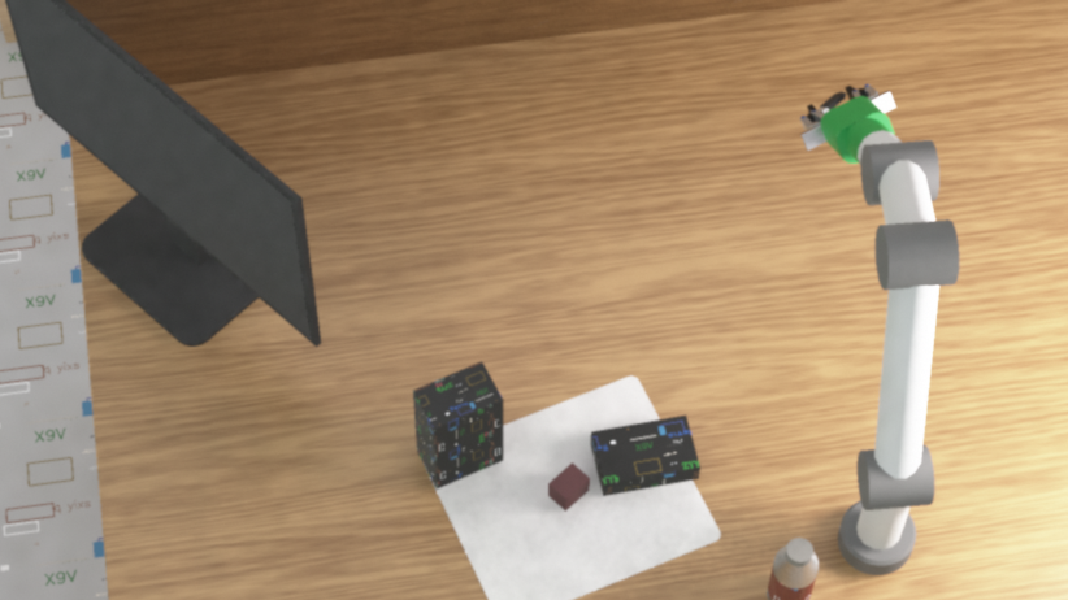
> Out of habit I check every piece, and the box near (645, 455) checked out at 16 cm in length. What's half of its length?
It works out to 8 cm.
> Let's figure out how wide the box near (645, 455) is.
10 cm
